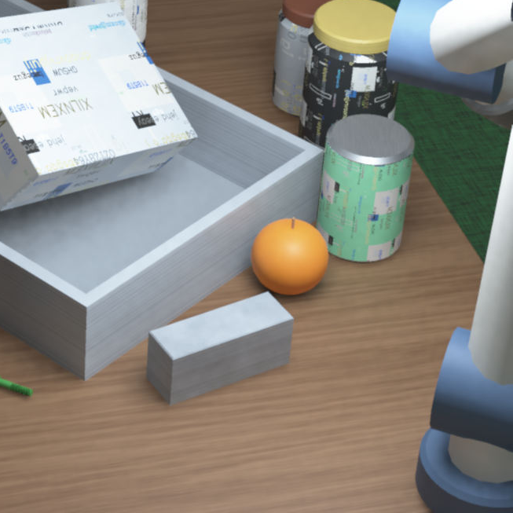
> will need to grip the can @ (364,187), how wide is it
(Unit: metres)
0.07 metres
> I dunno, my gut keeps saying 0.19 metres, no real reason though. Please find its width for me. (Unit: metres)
0.07 metres
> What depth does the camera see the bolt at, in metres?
1.44 metres
